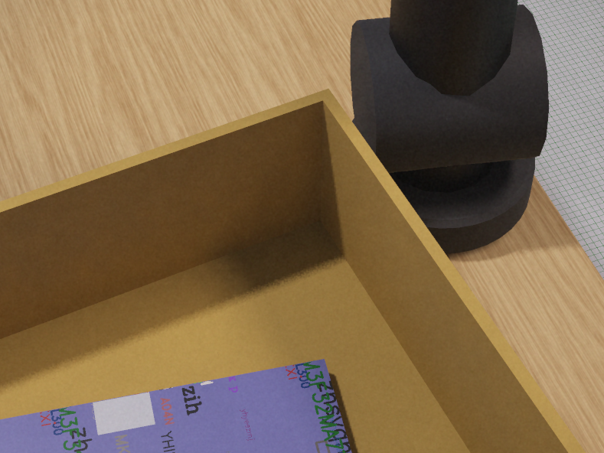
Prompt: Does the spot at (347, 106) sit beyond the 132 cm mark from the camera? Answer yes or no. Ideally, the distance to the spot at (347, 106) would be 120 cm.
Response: No.

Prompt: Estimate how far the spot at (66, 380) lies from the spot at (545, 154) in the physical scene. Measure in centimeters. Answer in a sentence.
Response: It comes to 108 cm.

